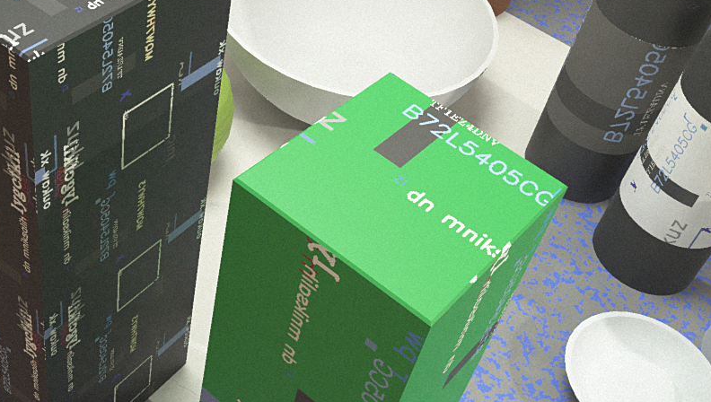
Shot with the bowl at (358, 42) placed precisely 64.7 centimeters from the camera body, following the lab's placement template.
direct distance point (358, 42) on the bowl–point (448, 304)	41.8 centimeters
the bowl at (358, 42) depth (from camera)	64.7 centimeters
